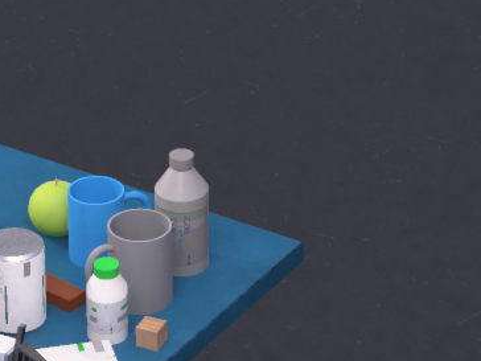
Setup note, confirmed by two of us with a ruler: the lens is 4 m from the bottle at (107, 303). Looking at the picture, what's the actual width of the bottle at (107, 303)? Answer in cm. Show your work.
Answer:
Distance from the camera: about 400.0 cm, as given
Edges: (86, 300), (127, 300)
Span in the image = 127 - 86 = 41 px
Focal length: about 3380 px
Actual span = distance from the camera * span in the image / focal length = 400.0 * 41 / 3380 = 4.9 cm
